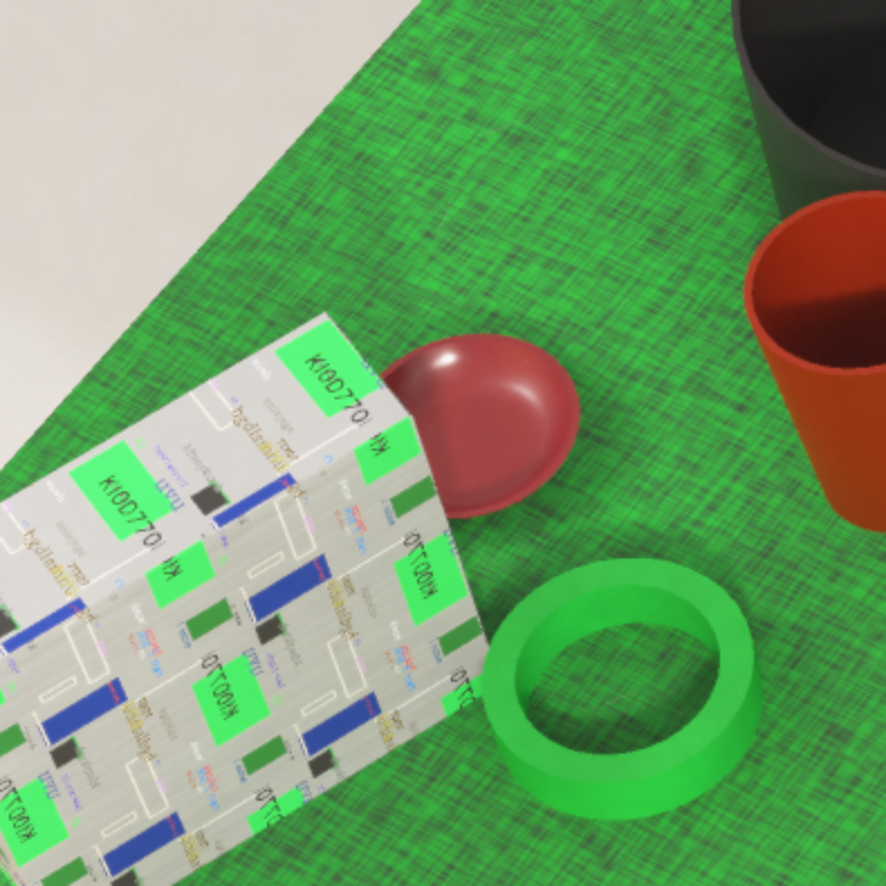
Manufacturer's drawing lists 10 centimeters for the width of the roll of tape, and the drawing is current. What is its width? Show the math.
True size: about 10.0 cm (from the question)
So the width is 10.0 cm.
